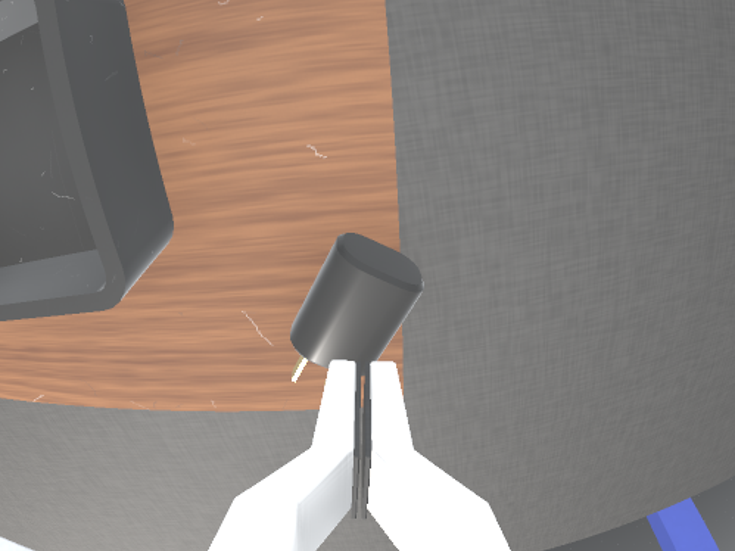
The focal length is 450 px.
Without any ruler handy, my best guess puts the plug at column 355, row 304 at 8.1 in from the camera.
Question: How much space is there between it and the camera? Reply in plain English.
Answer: The plug at column 355, row 304 is at a depth of 5 in.

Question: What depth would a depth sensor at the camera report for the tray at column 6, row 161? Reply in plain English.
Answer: The tray at column 6, row 161 sits 4.7 in from the camera.

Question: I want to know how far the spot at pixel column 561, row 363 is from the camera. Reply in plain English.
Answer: The scene depth at the spot at pixel column 561, row 363 is 6.9 in.

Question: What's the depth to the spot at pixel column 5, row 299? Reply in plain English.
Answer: The distance between the lens and the spot at pixel column 5, row 299 is 4.3 in.

